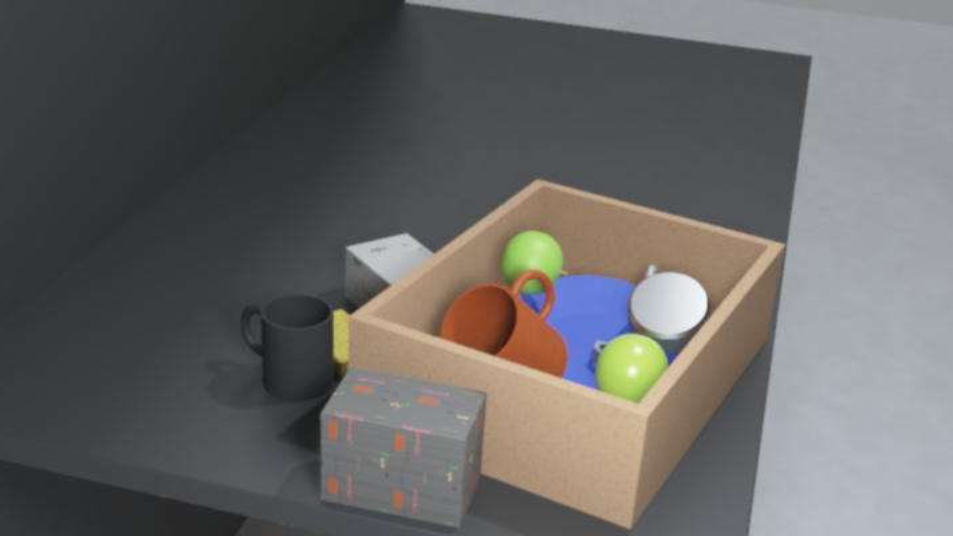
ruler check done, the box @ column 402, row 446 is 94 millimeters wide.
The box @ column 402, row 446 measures 94 millimeters across.
